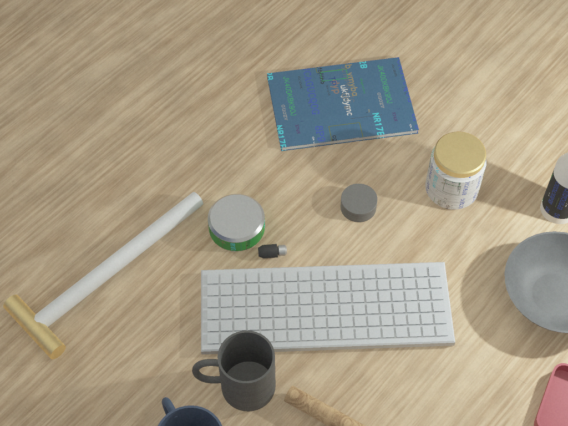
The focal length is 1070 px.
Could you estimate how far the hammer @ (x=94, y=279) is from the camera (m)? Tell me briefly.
The depth of the hammer @ (x=94, y=279) is 1.55 m.
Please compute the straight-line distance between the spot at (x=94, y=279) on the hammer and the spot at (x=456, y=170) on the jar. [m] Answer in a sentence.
Taking depth into account, the spot at (x=94, y=279) on the hammer and the spot at (x=456, y=170) on the jar are 0.55 m apart.
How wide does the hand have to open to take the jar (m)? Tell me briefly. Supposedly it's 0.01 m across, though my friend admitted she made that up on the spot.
Edge to edge, the jar spans 0.08 m.
